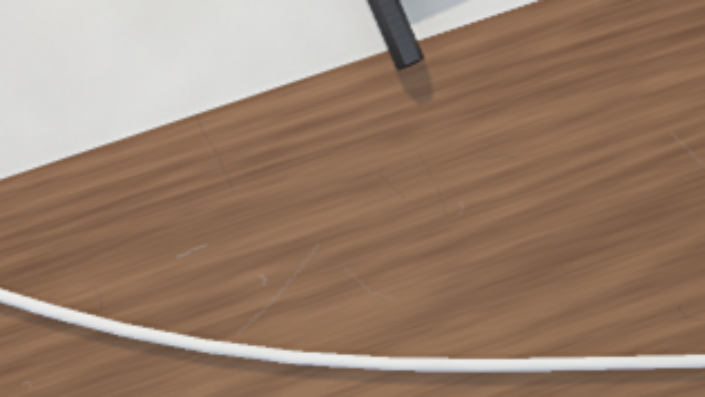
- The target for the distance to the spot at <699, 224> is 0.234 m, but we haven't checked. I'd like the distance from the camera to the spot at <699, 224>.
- 0.236 m
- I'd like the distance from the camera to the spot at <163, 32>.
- 0.23 m
